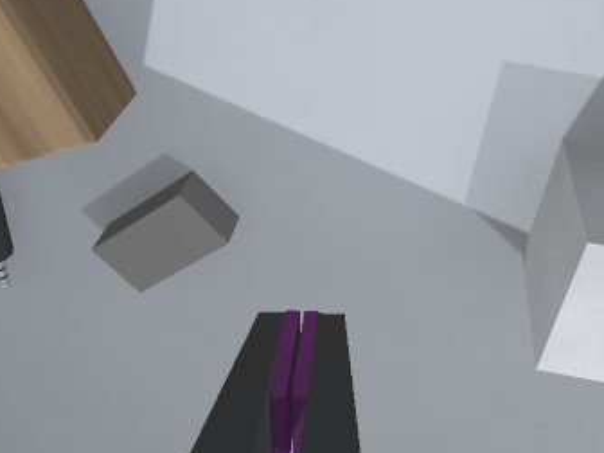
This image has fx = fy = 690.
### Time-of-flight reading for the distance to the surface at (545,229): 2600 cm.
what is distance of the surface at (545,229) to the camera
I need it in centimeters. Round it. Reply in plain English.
That 2600 cm doesn't fit this picture. I'd estimate 17 cm.

